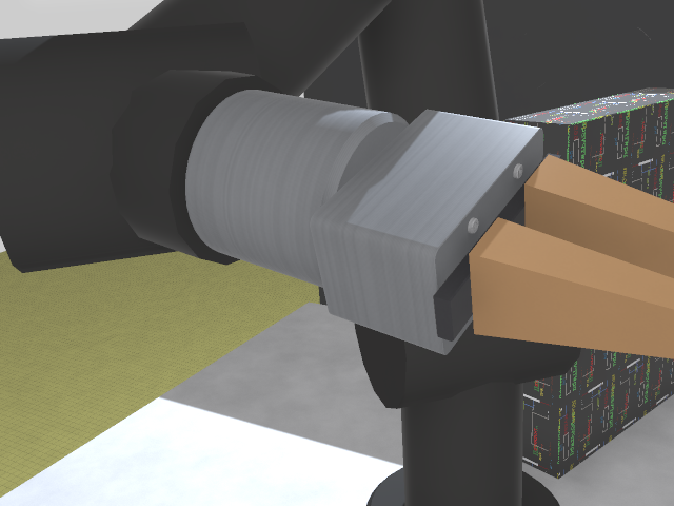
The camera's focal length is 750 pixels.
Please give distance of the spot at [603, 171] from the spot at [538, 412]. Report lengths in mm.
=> 200
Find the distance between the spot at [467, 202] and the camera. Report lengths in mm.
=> 237
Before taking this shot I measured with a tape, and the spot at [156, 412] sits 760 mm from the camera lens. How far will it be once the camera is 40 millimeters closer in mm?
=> 720
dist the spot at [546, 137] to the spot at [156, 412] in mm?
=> 470
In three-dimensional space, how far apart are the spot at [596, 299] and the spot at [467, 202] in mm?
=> 50
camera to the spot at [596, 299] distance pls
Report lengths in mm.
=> 214
